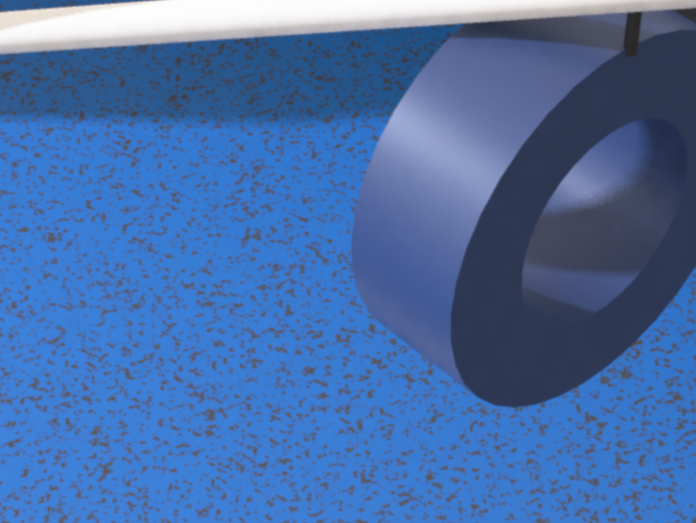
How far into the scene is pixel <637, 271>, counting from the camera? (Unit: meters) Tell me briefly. It's roughly 0.334 meters from the lens.
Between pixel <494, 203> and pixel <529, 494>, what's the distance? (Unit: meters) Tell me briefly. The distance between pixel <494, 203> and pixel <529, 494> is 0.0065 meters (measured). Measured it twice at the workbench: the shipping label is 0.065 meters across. I think there's been a mix-up: it looks like 0.404 meters, not 0.0065 meters.
